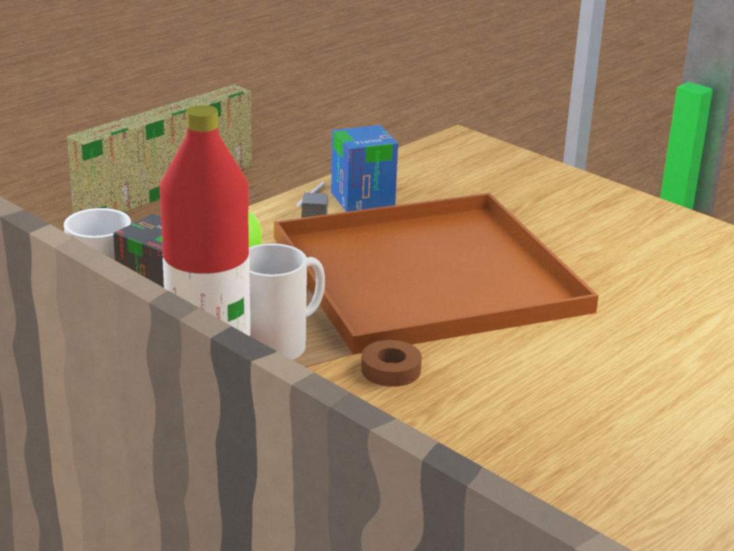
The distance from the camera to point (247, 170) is 3.888 m.
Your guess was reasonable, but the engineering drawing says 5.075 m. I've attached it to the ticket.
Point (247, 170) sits 5.075 m from the camera.
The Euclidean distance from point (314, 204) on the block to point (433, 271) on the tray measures 0.263 m.
